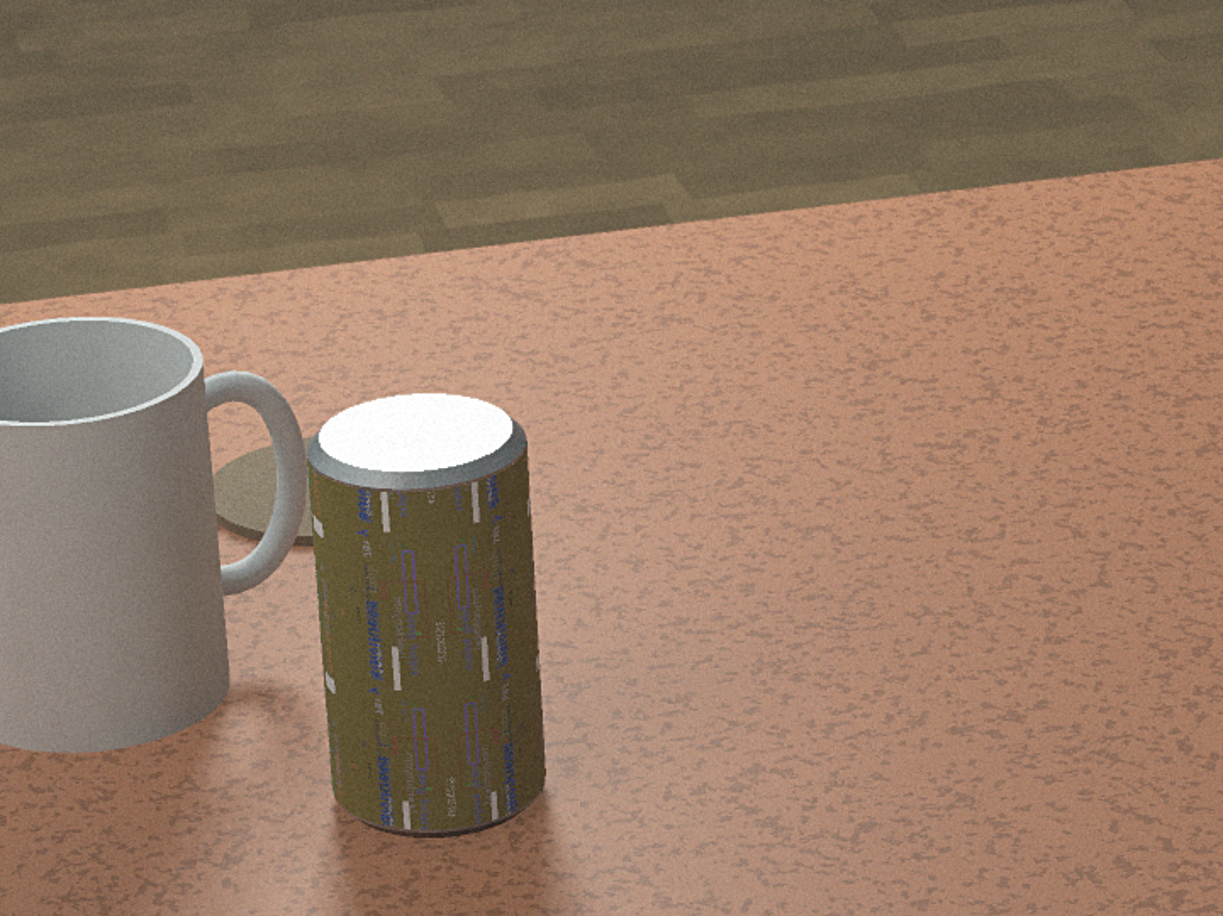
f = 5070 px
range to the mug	1.58m
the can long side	0.13m
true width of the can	0.06m
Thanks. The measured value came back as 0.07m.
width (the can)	0.07m
